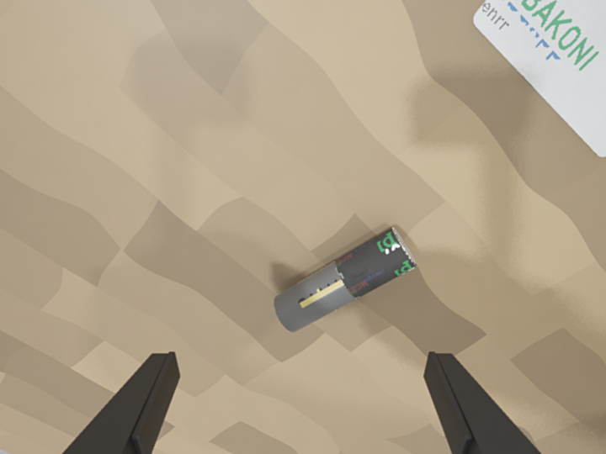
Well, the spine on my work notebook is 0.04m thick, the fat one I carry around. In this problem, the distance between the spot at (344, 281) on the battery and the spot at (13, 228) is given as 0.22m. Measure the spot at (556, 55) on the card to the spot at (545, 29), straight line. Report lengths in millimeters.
around 15 mm
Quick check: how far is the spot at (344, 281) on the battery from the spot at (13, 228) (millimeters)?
220 mm
